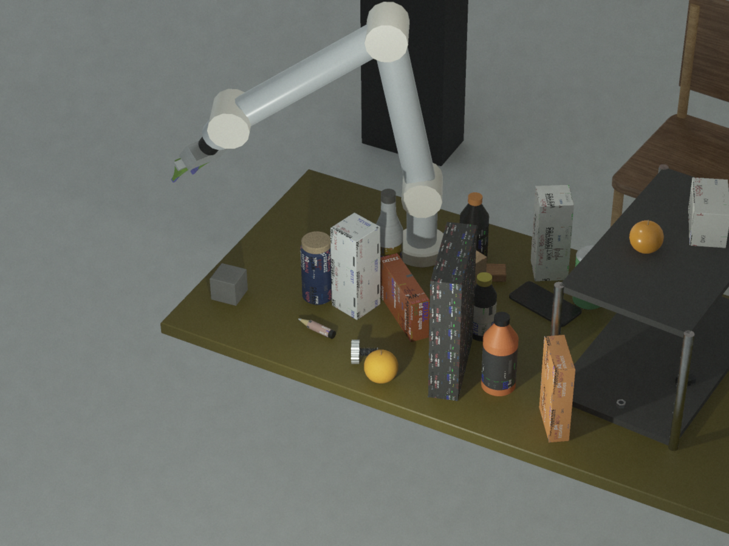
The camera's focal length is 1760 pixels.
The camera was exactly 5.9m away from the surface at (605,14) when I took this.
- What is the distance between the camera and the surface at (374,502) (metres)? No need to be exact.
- 4.1m
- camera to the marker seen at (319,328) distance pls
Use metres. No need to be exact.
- 3.3m
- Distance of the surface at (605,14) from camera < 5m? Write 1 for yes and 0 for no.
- 0
